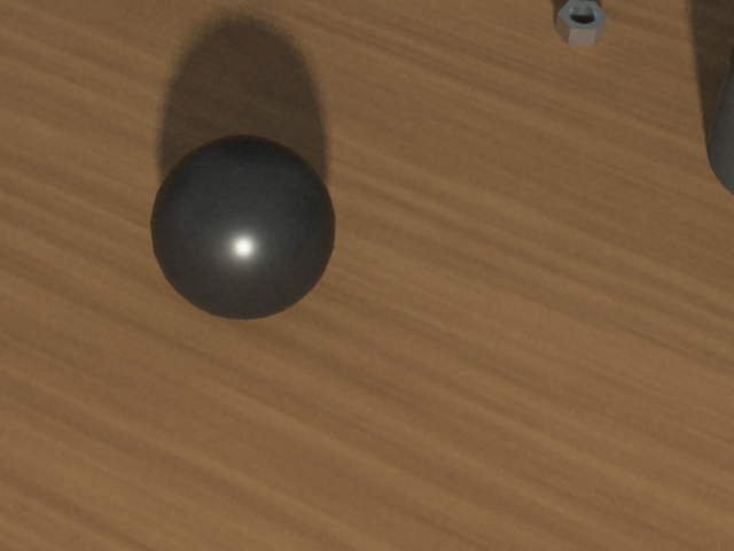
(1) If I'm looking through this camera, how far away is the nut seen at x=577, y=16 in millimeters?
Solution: It's 601 millimetres away.
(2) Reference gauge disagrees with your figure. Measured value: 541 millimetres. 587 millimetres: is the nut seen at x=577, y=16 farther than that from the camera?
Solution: no
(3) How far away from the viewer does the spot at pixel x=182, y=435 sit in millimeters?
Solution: The camera is 431 millimetres from the spot at pixel x=182, y=435.
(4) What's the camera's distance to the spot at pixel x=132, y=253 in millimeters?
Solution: It's 471 millimetres away.
